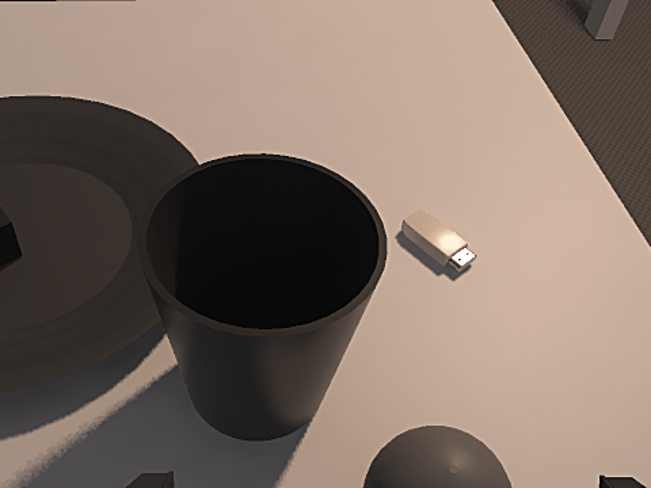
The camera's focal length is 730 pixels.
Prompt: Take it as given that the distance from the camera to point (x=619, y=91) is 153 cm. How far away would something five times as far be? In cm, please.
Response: 765

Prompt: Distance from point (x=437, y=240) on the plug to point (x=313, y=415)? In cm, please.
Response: 11

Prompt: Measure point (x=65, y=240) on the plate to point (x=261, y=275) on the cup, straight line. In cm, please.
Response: 10

